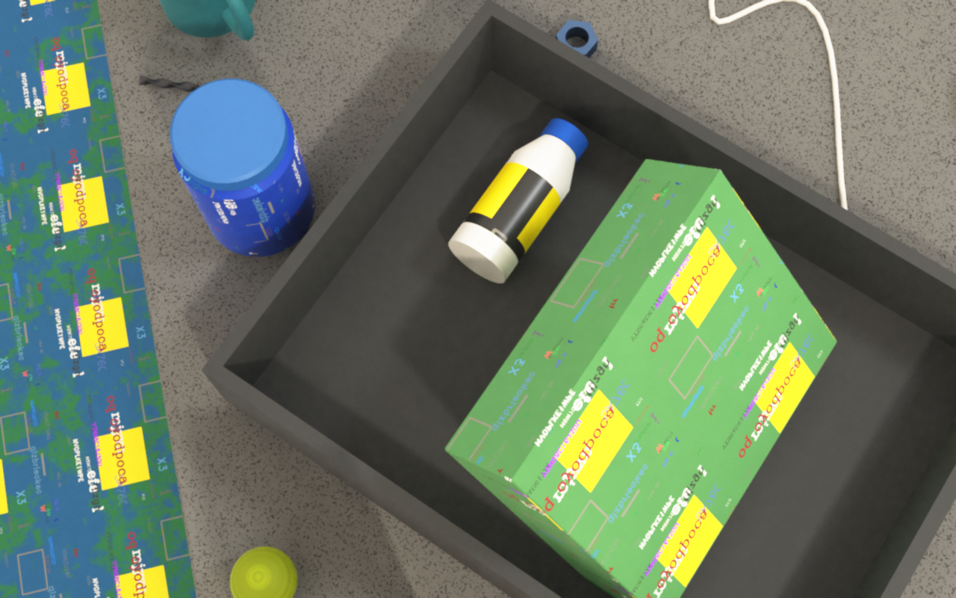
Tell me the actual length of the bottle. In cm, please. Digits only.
11.5
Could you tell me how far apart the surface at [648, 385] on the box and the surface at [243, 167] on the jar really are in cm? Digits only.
26.3
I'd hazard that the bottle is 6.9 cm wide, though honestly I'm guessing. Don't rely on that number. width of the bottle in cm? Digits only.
4.3
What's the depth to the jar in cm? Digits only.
73.5
